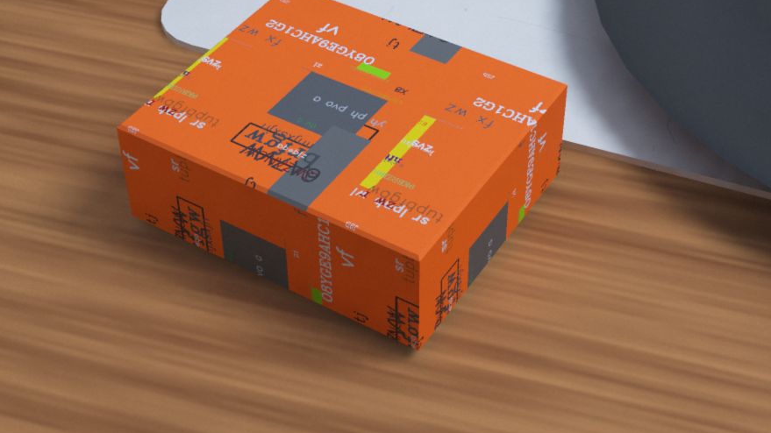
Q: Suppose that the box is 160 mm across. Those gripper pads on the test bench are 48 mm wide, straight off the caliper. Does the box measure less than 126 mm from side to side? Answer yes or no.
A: no
